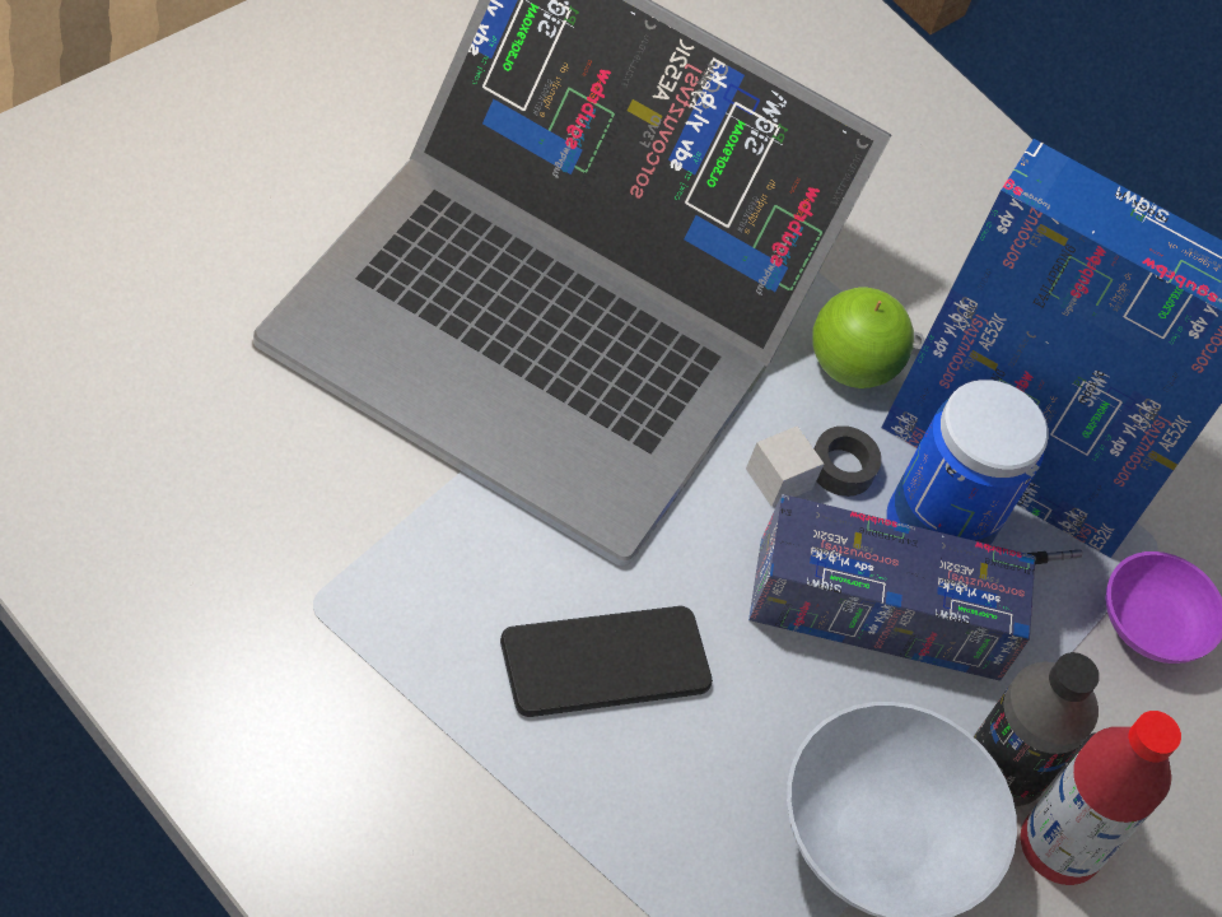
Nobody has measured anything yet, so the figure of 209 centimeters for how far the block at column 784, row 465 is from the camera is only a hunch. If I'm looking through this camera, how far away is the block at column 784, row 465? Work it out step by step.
True span: about 4.9 cm
Endpoints: (756, 484), (811, 447)
Span in pixels = sqrt((811 - 756)^2 + (484 - 447)^2) = 66 px
Focal length: about 2260 px
Depth = focal length * true span / span in pixels = 2260 * 4.9 / 66 = 167.8 cm
